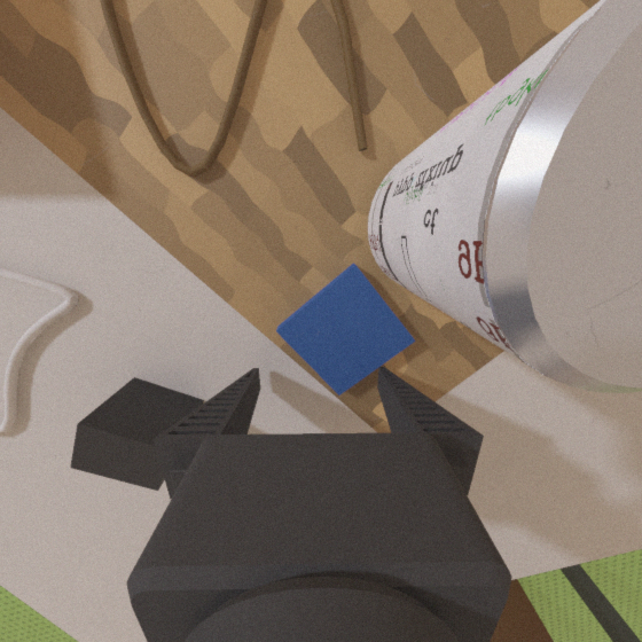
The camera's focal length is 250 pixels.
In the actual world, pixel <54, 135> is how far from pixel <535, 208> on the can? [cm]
19.9 cm.
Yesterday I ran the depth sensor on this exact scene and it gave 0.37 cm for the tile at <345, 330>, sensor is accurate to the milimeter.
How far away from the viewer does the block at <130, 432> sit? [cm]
13.6 cm.
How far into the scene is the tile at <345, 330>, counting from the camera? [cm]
That 0.37 cm doesn't fit this picture. I'd estimate 15.3 cm.
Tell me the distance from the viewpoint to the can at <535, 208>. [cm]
3.8 cm.
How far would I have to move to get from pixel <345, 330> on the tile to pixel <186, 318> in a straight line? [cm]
9.9 cm.
